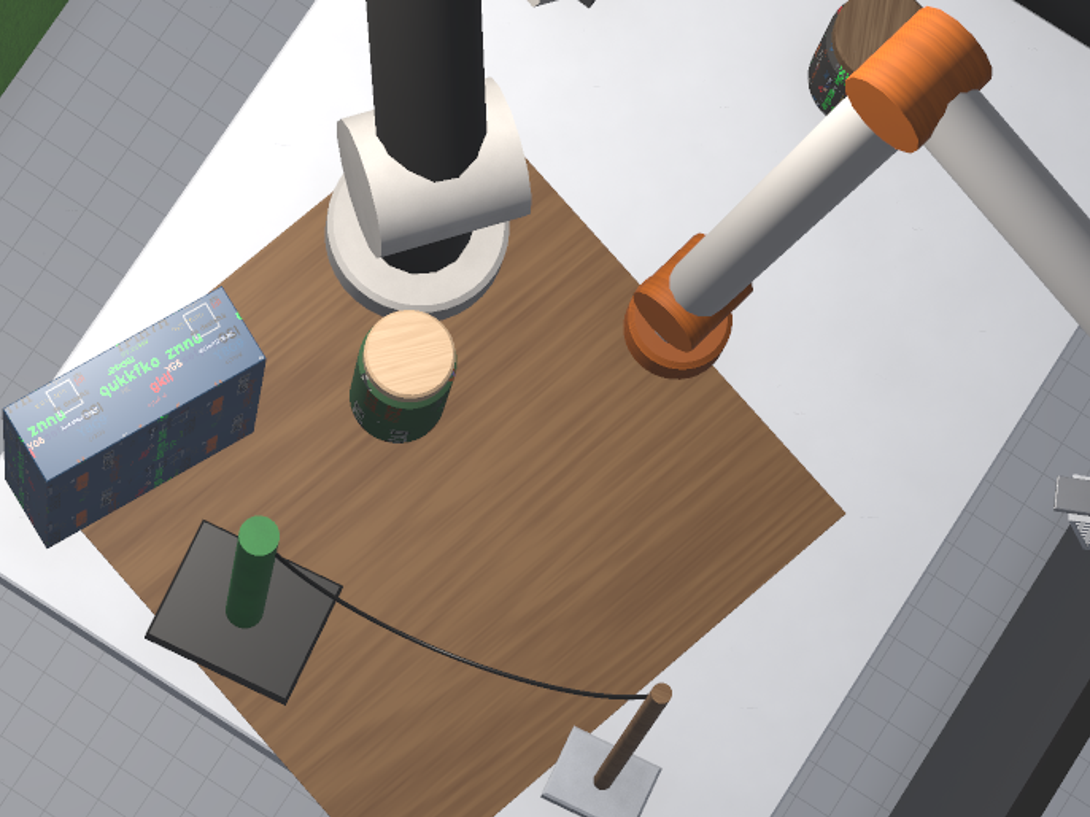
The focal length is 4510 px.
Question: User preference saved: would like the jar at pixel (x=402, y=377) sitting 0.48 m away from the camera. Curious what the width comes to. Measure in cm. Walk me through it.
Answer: Depth ≈ 302.6 cm
Opposite edges: (357, 361), (449, 391)
Size in the image = sqrt((449 - 357)^2 + (391 - 361)^2) = 97 px
Actual size = depth * size in the image / focal length = 302.6 * 97 / 4510 = 6.5 cm
